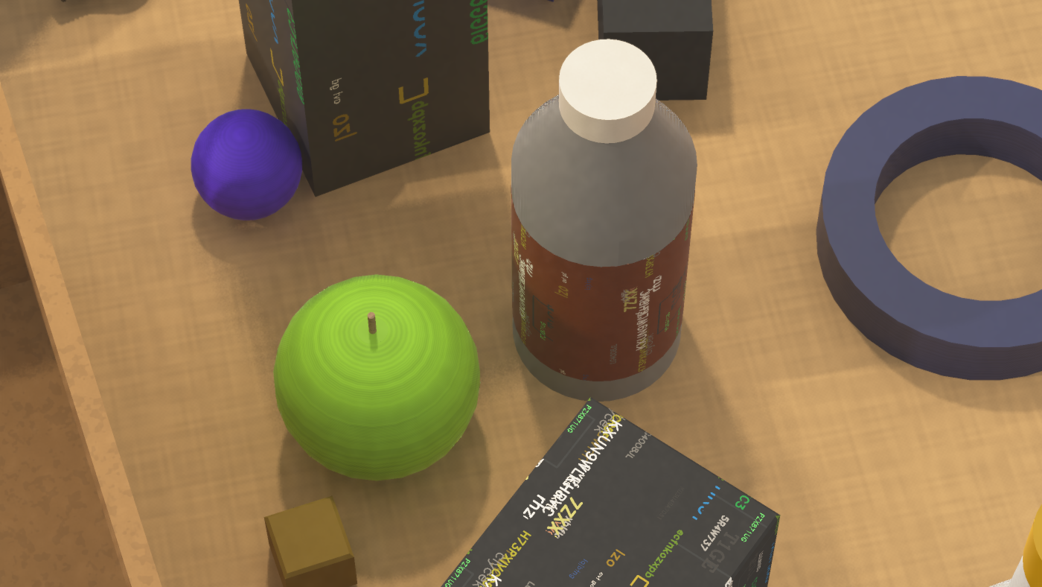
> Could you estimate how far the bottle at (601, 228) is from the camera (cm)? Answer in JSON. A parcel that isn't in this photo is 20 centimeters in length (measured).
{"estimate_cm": 89.2}
